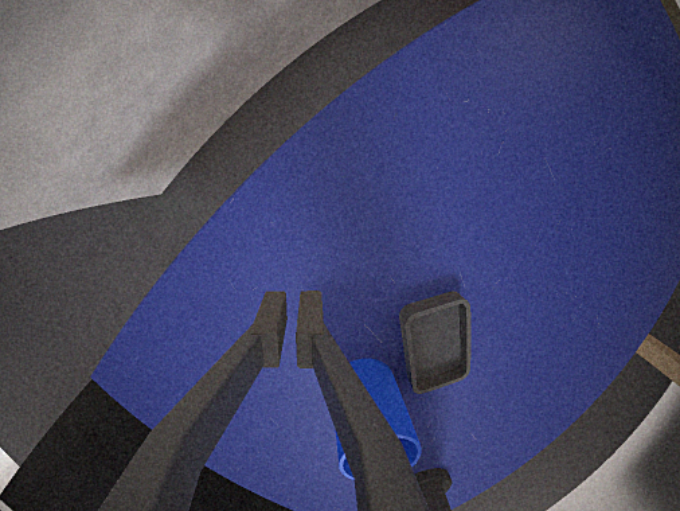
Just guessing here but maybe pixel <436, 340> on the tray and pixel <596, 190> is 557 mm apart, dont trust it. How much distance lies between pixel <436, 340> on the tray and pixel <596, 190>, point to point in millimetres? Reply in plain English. The 3D distance between pixel <436, 340> on the tray and pixel <596, 190> comes to 273 mm.
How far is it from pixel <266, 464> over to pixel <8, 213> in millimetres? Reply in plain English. The segment joining pixel <266, 464> and pixel <8, 213> has a length of 536 mm.
